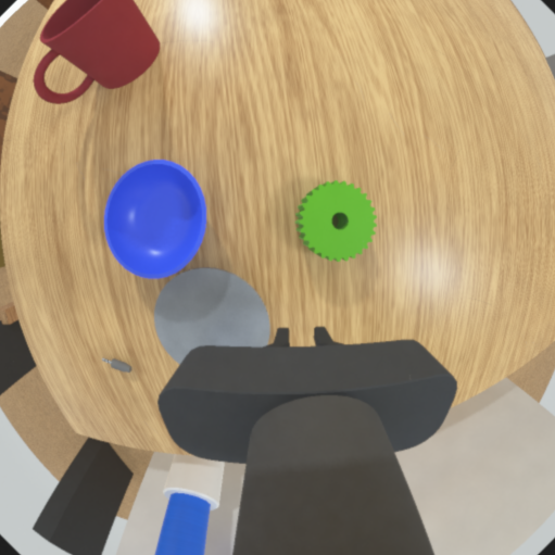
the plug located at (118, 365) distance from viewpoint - 0.18 m
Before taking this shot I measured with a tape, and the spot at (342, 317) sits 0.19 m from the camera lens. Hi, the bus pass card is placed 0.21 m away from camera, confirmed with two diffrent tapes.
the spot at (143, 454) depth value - 1.43 m
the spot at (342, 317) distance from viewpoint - 0.19 m
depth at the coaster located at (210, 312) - 0.18 m
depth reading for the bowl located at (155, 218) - 0.16 m
